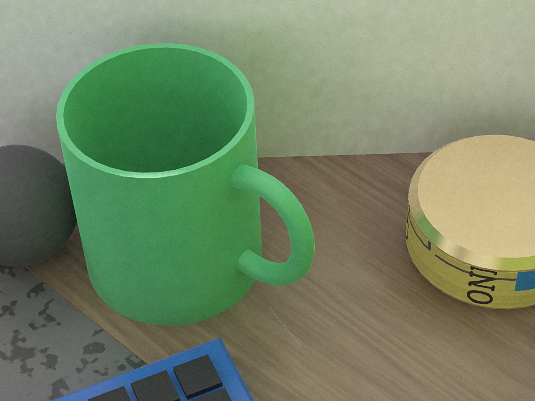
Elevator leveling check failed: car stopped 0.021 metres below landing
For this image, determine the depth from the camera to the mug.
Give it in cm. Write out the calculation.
Real size ≈ 12.6 cm
Opposite edges: (118, 51), (224, 310)
Apparent size = √((224 - 118)² + (310 - 51)²) = 280 px
Focal length ≈ 1250 px
Depth = focal length · real size / apparent size = 1250 · 12.6 / 280 = 56.2 cm
